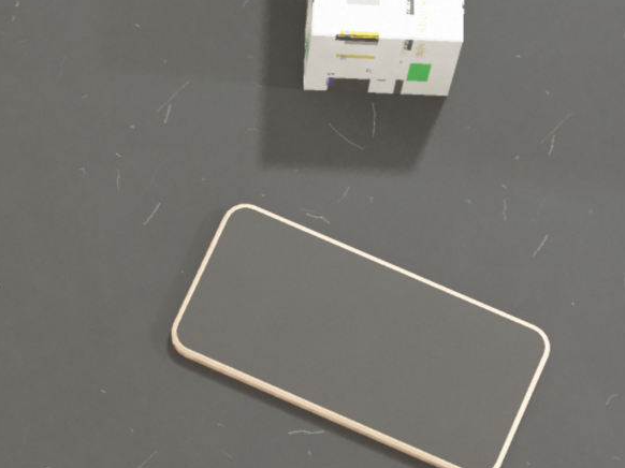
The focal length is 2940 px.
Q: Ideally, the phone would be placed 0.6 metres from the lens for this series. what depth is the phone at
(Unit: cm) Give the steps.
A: True span: about 15.9 cm
Edges: (198, 271), (522, 412)
Span in the image = sqrt((522 - 198)^2 + (412 - 271)^2) = 353 px
Distance = focal length * true span / span in the image = 2940 * 15.9 / 353 = 132.4 cm
